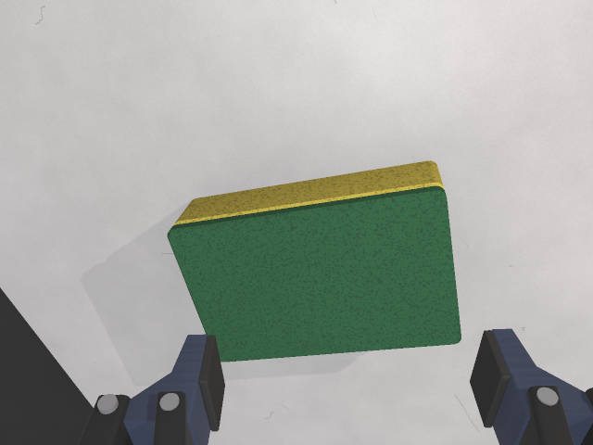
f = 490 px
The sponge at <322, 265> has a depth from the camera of 0.193 m.
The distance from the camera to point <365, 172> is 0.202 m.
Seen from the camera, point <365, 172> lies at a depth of 0.202 m.
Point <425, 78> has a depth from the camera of 0.185 m.
